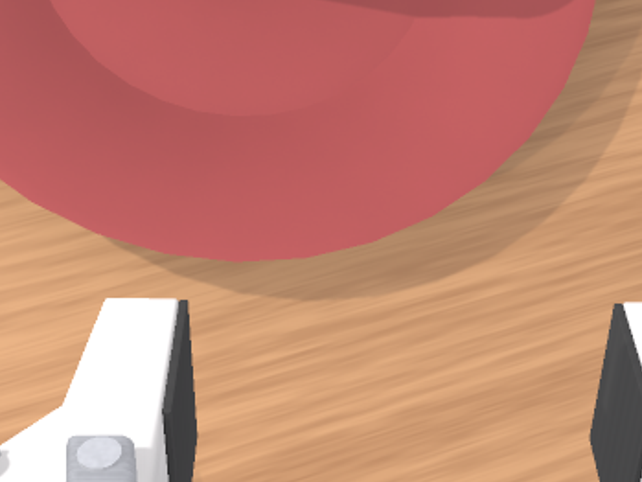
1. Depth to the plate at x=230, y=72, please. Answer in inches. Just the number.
10.9
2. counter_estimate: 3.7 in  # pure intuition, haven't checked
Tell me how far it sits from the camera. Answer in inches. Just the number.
10.9
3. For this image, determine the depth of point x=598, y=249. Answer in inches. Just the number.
11.2
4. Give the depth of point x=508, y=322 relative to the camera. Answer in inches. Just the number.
10.9
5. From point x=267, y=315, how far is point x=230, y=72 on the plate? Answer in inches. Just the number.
2.1
